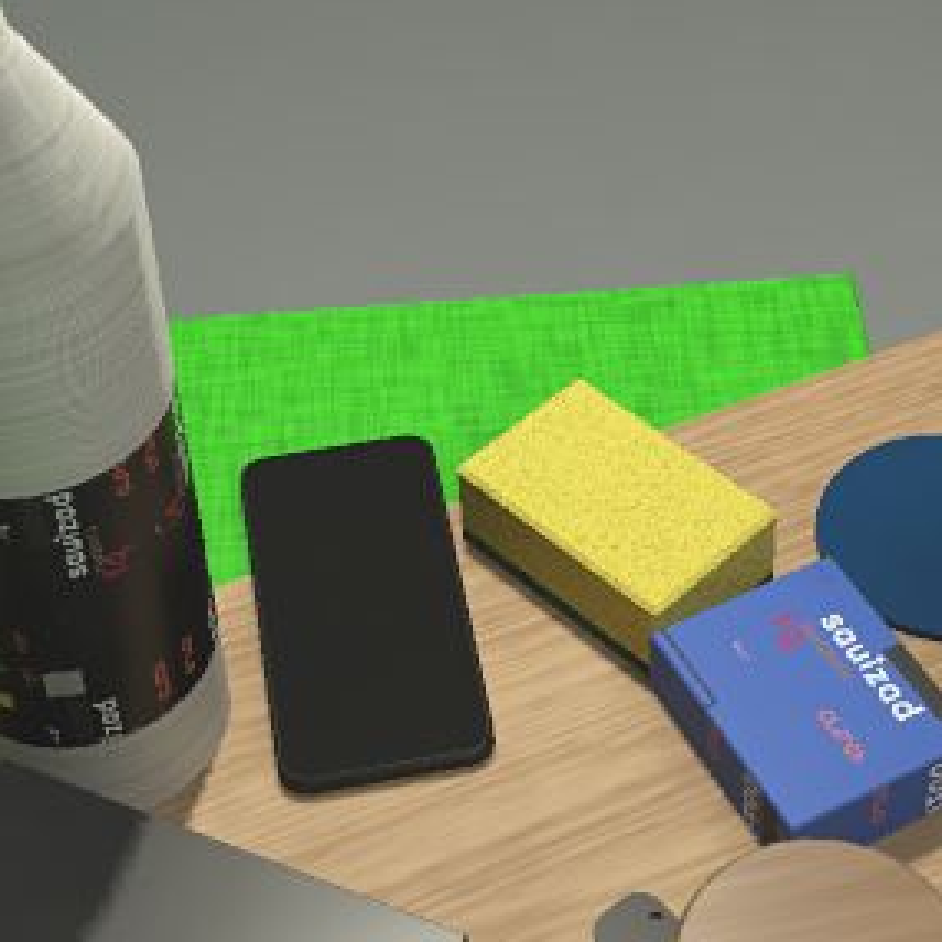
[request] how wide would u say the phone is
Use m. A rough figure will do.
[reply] 0.07 metres
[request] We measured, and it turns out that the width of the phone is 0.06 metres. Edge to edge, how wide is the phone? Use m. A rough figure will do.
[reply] 0.06 metres
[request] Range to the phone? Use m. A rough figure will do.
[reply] 0.71 metres
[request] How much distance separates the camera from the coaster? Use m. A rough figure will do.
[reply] 0.74 metres
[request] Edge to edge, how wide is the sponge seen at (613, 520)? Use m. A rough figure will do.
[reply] 0.08 metres
